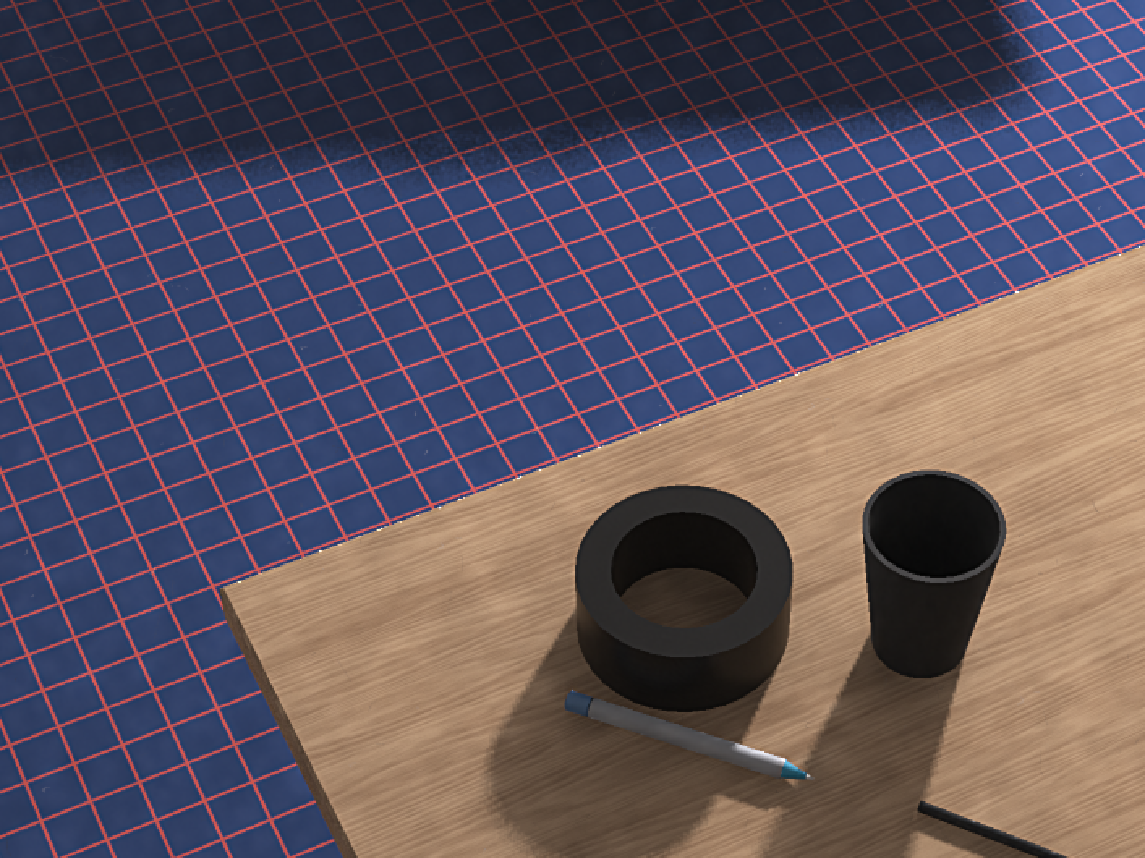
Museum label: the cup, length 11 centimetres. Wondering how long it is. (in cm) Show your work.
Actual size ≈ 11.0 cm (given)
There's nothing to calculate: the length is 11.0 cm.
